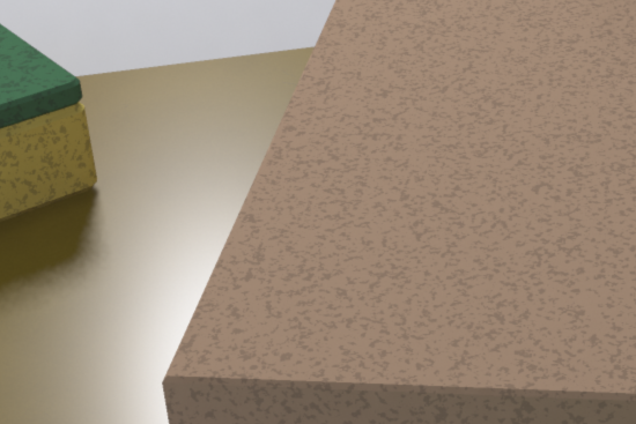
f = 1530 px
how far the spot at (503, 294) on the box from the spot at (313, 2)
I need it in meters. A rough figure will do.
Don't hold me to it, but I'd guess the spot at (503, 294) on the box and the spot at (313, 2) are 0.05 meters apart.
0.24
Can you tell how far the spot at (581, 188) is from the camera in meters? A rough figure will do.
0.28
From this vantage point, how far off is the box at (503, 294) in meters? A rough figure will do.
0.25
